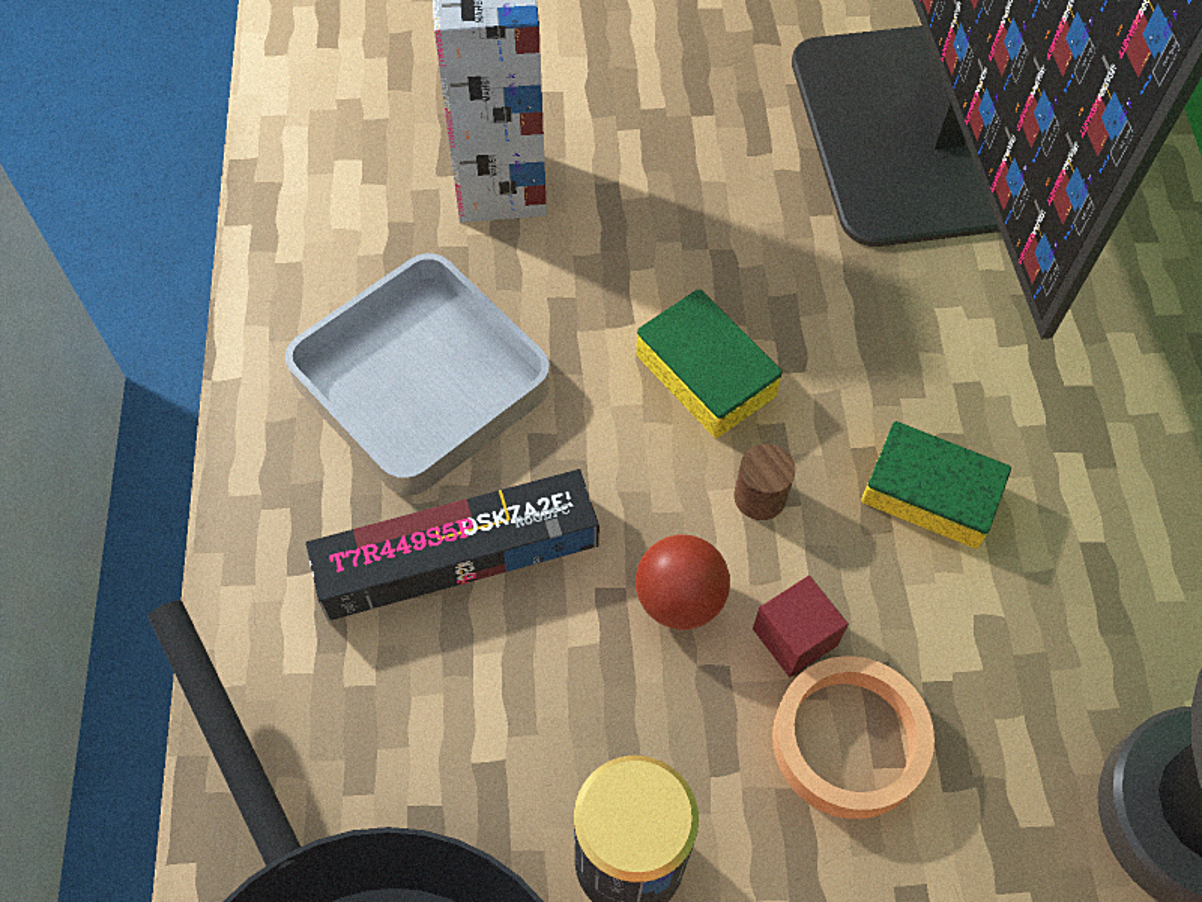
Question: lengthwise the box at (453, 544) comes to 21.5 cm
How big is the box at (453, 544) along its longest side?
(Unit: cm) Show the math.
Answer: Physical size = 21.5 cm, as given
So the length is 21.5 cm.
